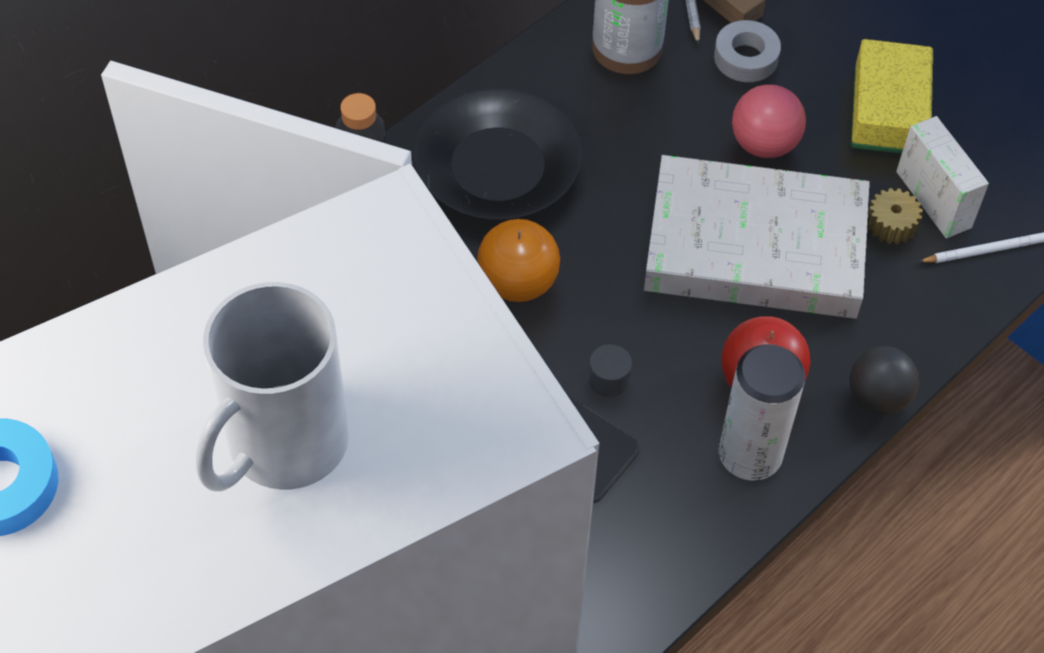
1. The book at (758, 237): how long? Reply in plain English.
About 7.4 inches.
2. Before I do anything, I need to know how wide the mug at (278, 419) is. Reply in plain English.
About 2.9 inches.
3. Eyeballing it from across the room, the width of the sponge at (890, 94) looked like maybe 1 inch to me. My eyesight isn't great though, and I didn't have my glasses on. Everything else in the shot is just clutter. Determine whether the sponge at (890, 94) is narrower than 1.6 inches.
No
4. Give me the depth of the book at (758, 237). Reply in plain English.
The depth is 61.6 inches.
